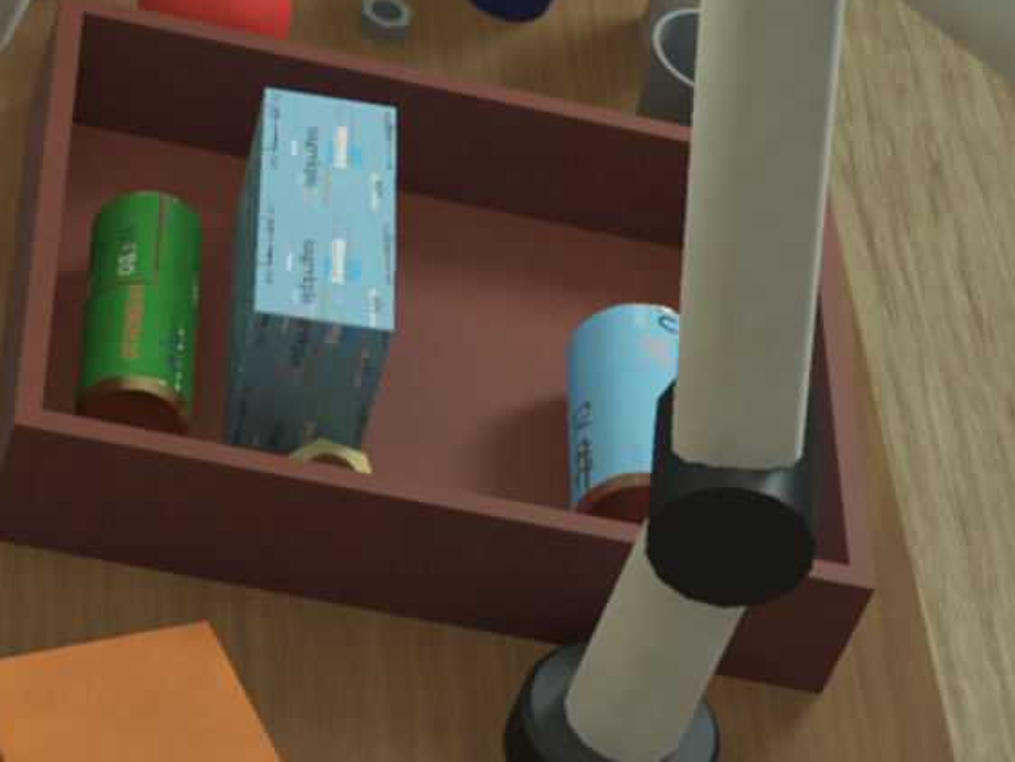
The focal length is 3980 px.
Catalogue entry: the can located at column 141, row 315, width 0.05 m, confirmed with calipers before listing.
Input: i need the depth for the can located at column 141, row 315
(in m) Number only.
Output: 1.8
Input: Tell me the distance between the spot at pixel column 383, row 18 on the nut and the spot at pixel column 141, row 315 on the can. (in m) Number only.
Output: 0.34
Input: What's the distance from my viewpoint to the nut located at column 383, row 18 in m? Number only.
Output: 2.1
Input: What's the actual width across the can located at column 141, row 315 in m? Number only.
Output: 0.05
